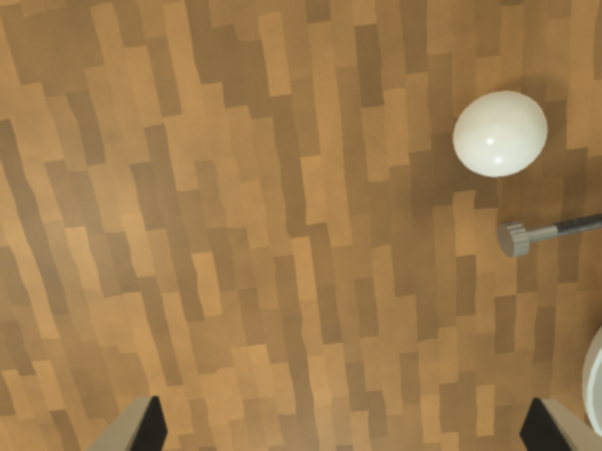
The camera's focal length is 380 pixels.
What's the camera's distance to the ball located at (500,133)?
167 mm.
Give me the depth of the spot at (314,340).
241 mm.
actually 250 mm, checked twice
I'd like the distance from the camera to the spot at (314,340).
250 mm.
